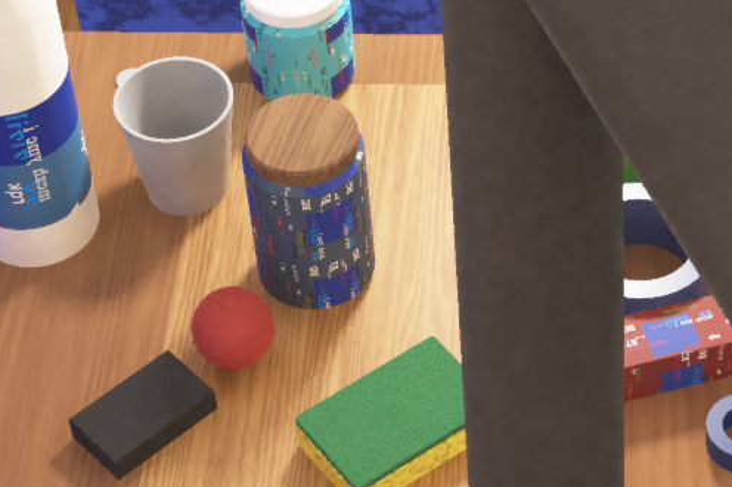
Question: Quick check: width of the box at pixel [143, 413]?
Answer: 0.05 metres

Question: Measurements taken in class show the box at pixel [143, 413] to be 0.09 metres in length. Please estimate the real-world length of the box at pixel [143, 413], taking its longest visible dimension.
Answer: 0.09 metres

